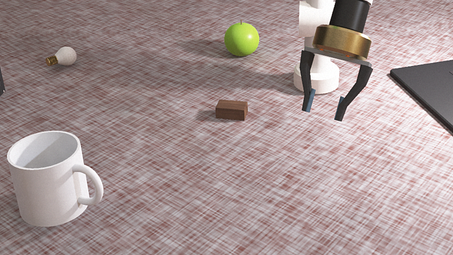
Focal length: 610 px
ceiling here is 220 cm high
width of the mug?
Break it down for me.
Distance from the camera ≈ 73.7 cm
Endpoints: (14, 187), (90, 168)
Size in the image = √((90 - 14)² + (187 - 168)²) = 78 px
Actual size = distance from the camera · size in the image / focal length = 73.7 · 78 / 610 = 9.4 cm
